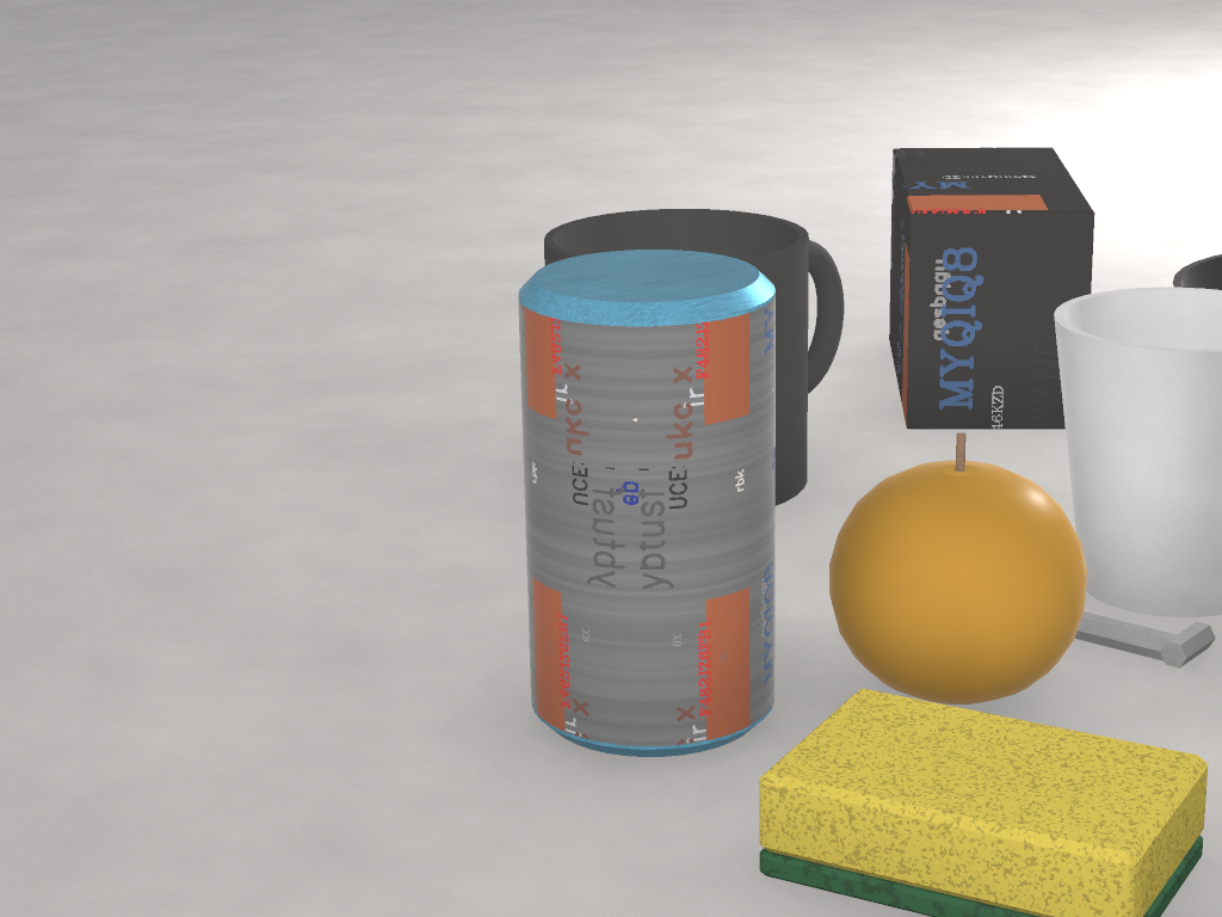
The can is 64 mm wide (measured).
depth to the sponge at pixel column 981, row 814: 512 mm
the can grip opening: 64 mm
